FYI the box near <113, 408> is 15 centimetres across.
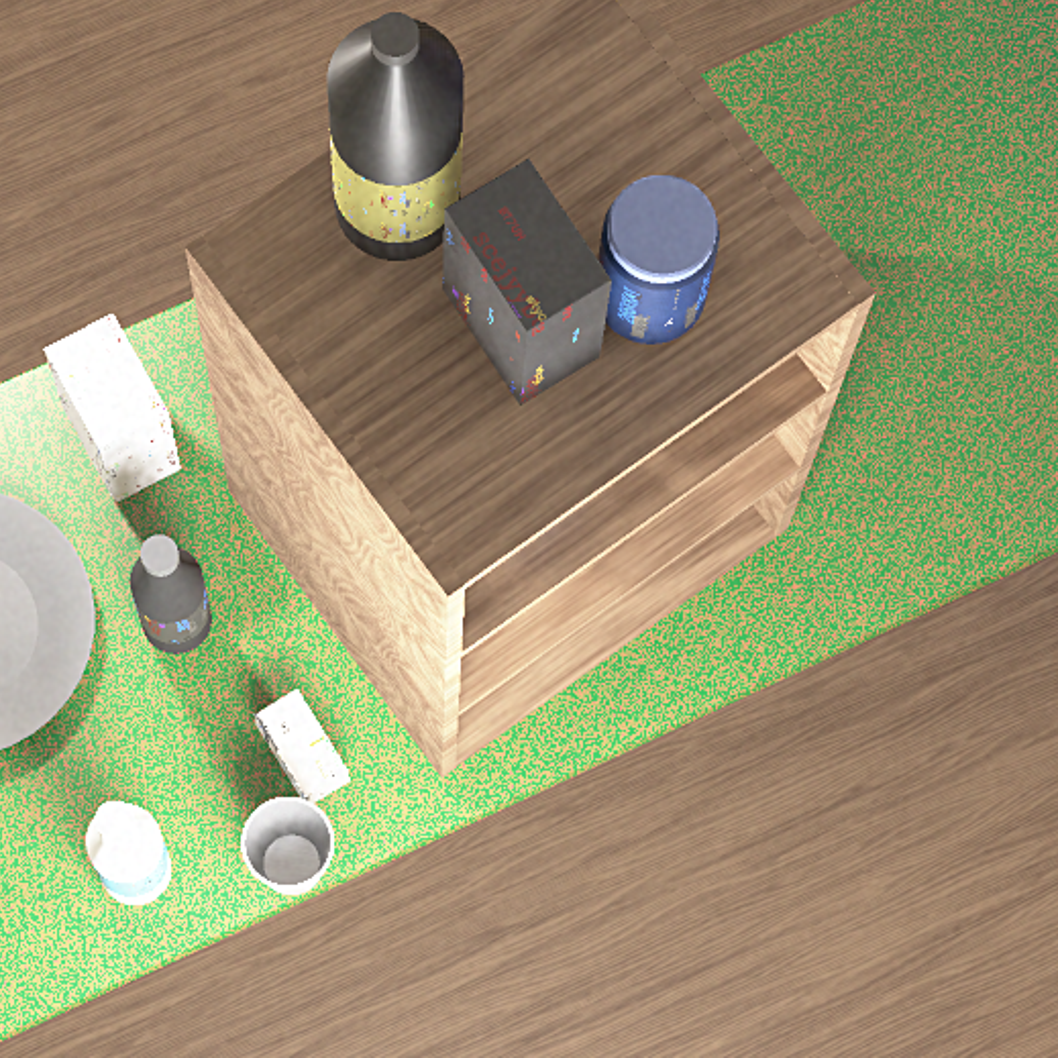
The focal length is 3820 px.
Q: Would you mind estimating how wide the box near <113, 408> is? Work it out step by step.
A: True size ≈ 15.0 cm (given)
No estimate is needed, so the answer is 15.0 cm.
